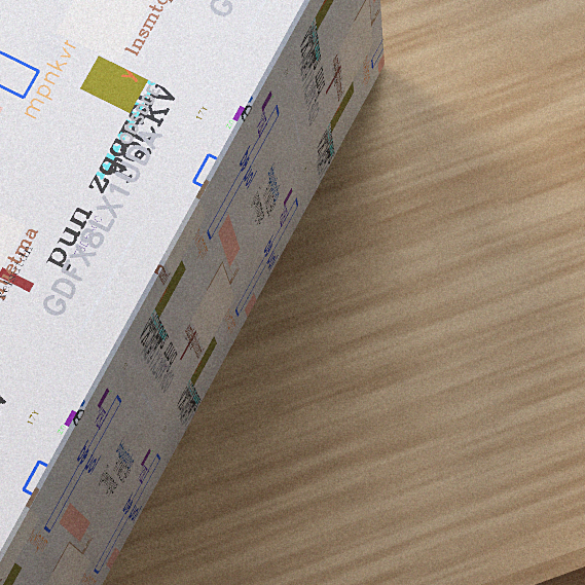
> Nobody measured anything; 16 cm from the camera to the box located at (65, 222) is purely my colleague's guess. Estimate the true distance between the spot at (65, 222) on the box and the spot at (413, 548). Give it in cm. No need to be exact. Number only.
13
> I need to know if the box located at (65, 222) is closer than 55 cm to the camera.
Yes
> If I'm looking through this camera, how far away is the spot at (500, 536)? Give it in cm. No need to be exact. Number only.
51
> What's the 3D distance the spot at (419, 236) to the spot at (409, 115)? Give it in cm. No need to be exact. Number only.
3
